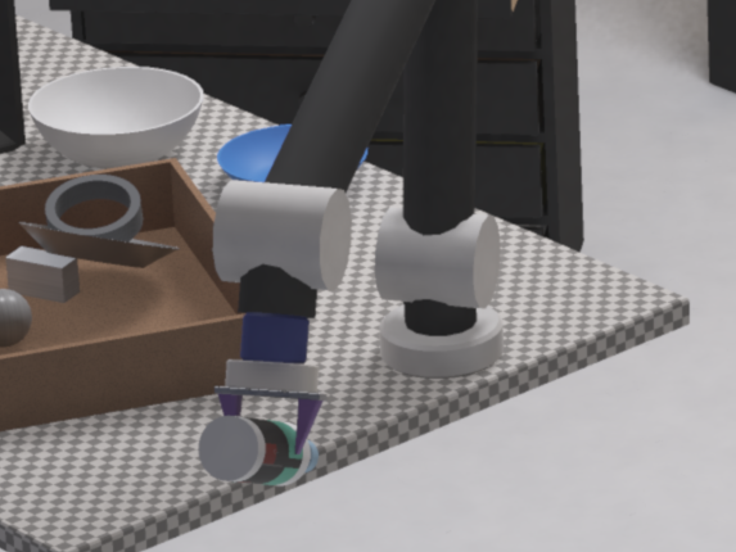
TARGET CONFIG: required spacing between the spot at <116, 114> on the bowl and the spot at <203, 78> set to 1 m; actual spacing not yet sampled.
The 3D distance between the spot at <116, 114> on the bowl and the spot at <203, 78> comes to 1.2 m.
